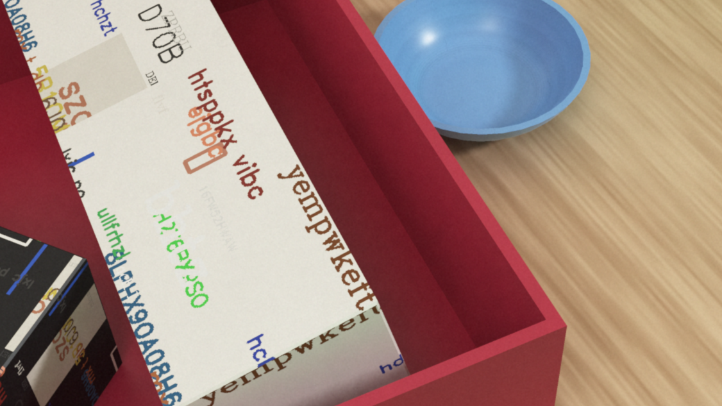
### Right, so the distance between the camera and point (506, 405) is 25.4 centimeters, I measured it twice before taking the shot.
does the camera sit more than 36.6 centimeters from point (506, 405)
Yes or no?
no

